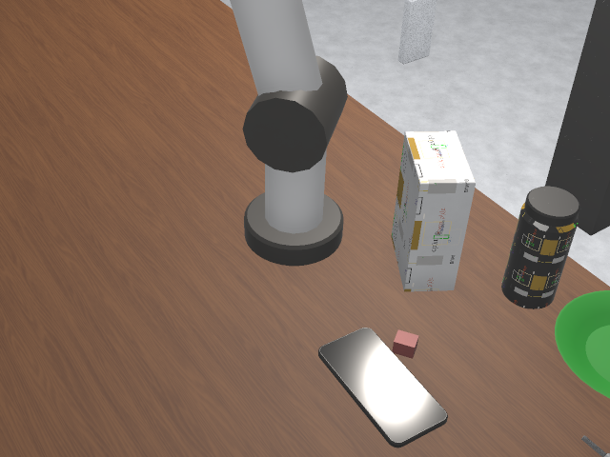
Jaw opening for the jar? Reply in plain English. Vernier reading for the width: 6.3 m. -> 6.3 m can't be right. It looks like about 6.3 centimetres.
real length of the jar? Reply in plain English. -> 15.2 centimetres end to end.
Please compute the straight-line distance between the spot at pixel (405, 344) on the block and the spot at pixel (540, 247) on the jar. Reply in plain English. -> Roughly 19 centimetres in a straight line.
